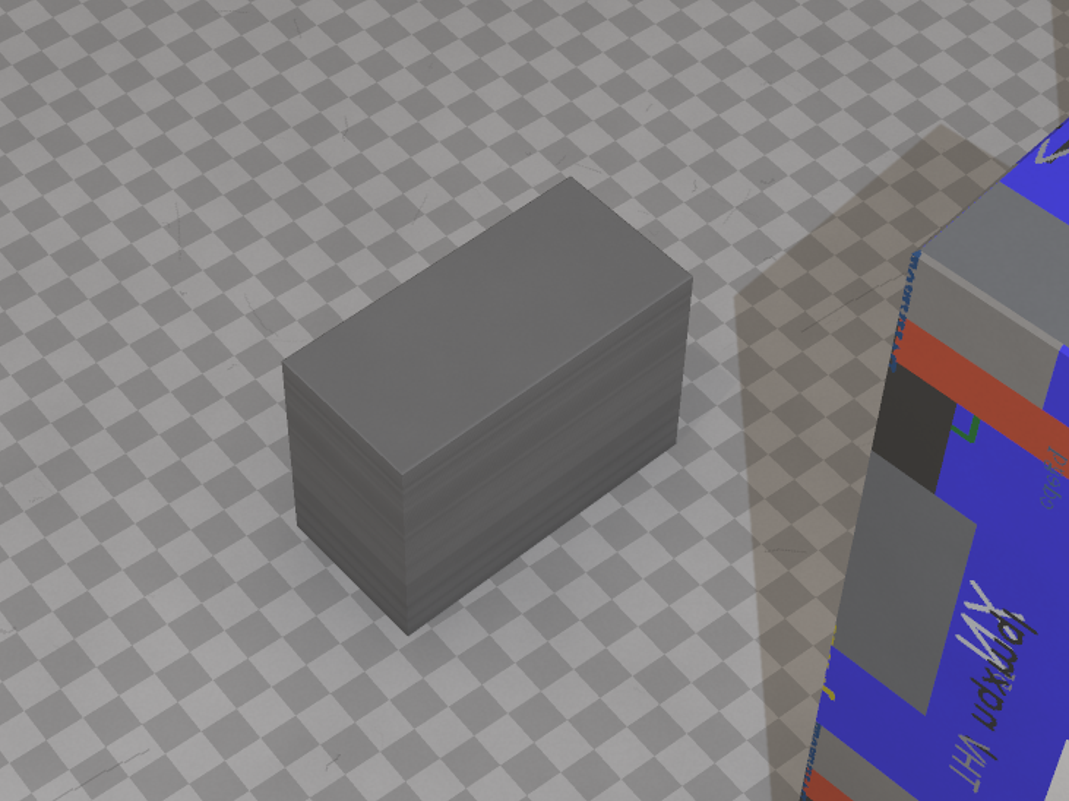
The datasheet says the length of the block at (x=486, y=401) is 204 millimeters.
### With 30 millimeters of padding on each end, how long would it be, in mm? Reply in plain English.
That comes to 264 millimeters.

